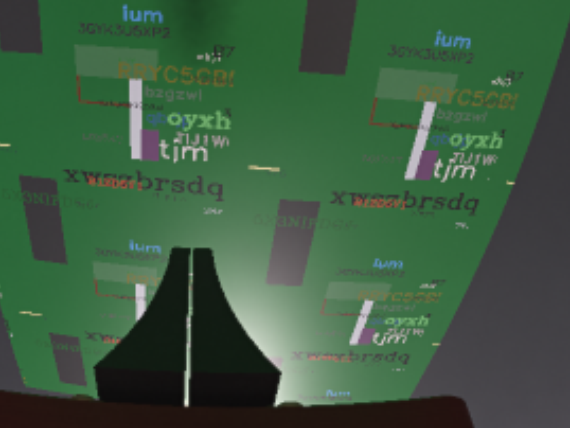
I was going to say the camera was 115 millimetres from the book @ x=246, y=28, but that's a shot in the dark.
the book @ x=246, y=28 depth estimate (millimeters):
127
